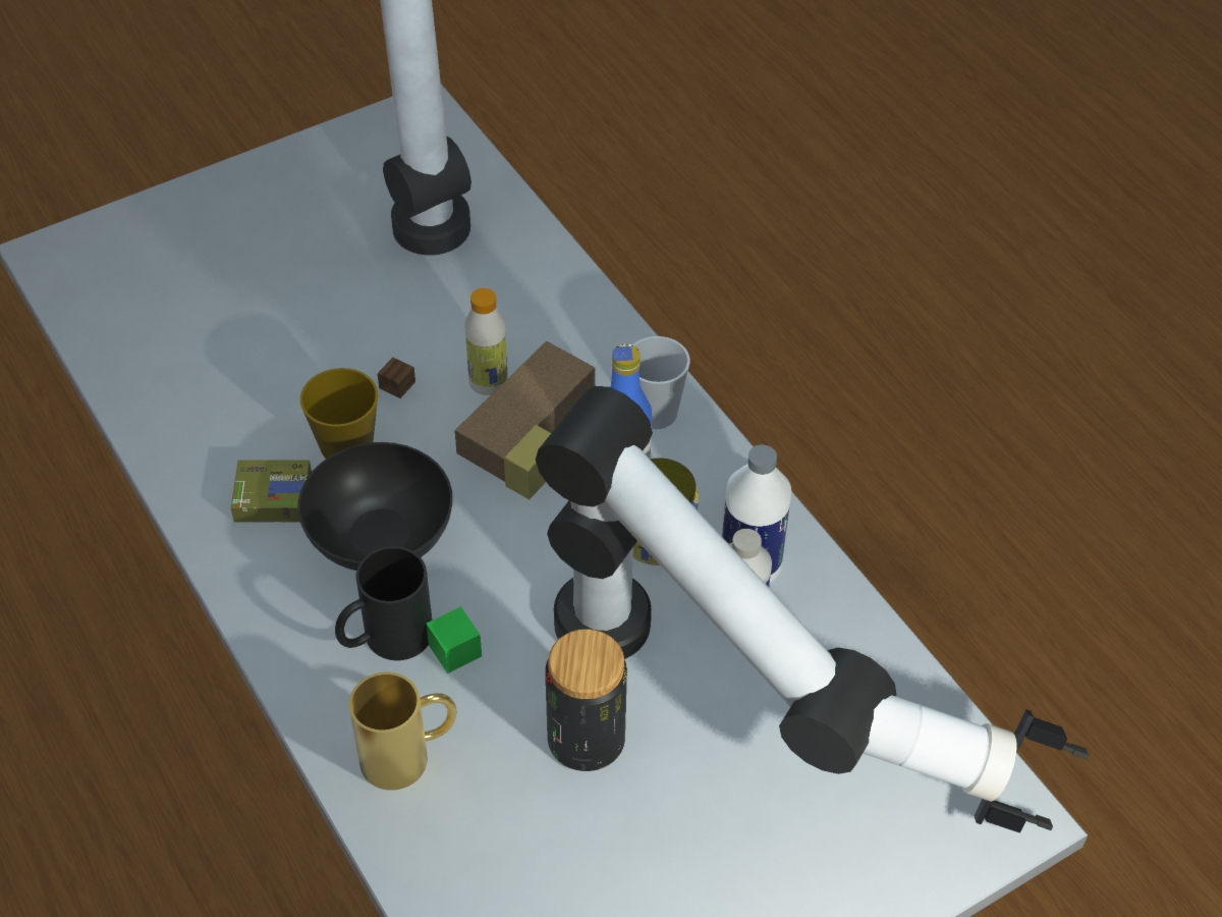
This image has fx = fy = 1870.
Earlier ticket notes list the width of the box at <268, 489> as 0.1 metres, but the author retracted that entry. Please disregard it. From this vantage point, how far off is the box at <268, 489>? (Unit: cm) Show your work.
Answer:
True size ≈ 7.5 cm
Opposite edges: (233, 490), (299, 490)
Size in pixels = 299 − 233 = 66 px
Distance from the camera = focal length × true size ÷ size in pixels = 1870 × 7.5 ÷ 66 = 212.5 cm
